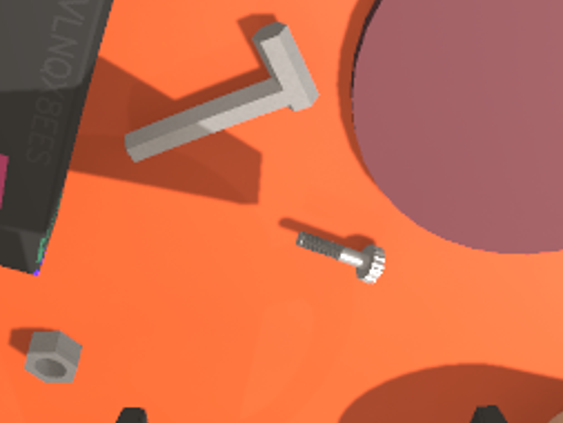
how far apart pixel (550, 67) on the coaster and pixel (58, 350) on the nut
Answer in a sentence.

The Euclidean distance from pixel (550, 67) on the coaster to pixel (58, 350) on the nut measures 153 millimetres.

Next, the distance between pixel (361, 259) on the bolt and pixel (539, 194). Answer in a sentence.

Measured point to point, pixel (361, 259) on the bolt and pixel (539, 194) are 47 millimetres apart.

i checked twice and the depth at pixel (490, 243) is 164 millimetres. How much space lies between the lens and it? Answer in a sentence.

Seen from the camera, pixel (490, 243) lies at a depth of 164 millimetres.

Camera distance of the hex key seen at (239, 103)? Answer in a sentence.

The camera depth at the hex key seen at (239, 103) is 135 millimetres.

